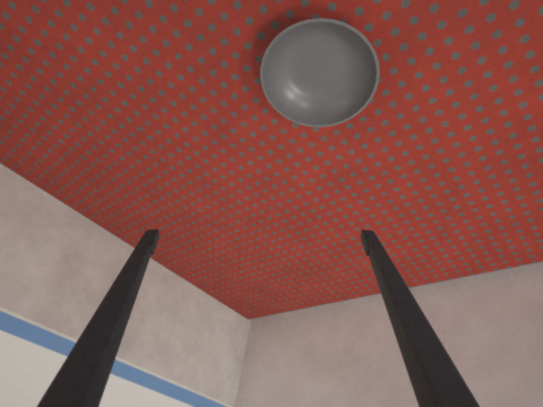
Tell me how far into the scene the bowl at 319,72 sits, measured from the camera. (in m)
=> It's about 0.413 m away.
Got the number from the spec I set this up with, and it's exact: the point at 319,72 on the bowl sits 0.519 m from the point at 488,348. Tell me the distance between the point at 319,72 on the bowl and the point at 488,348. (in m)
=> Using the given value, 0.519 m.
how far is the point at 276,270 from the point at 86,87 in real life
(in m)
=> It comes to 0.48 m.
